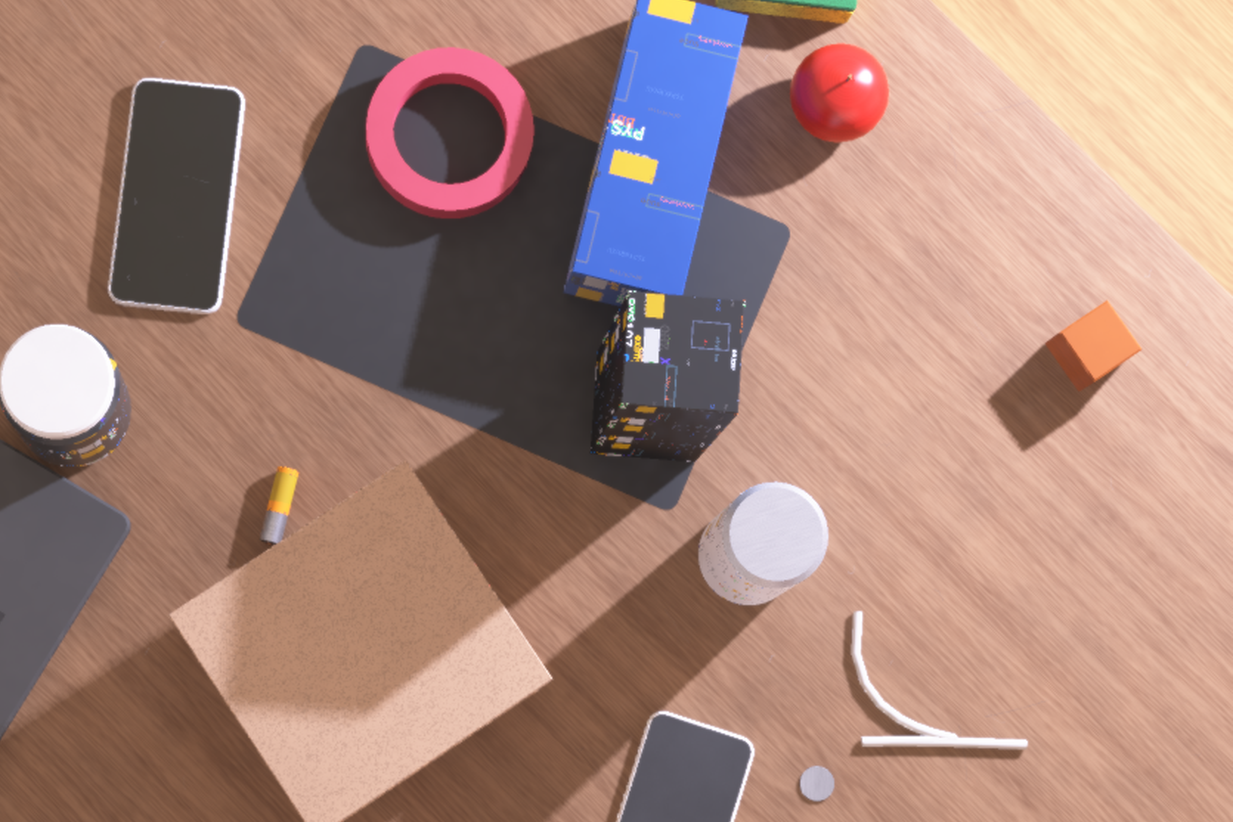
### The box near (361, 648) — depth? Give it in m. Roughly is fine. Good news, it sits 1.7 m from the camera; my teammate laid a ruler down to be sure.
1.7 m.

